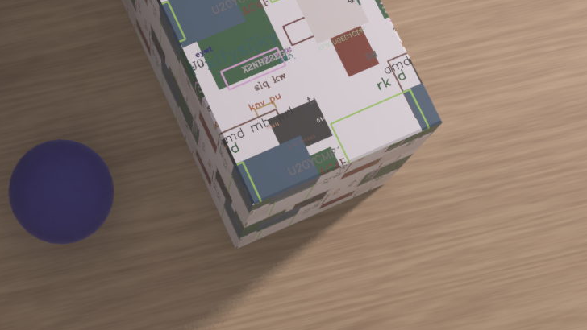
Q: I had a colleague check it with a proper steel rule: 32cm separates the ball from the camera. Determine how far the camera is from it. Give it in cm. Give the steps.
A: Distance ~ 32.0 cm, as given
Answer: 32.0 cm
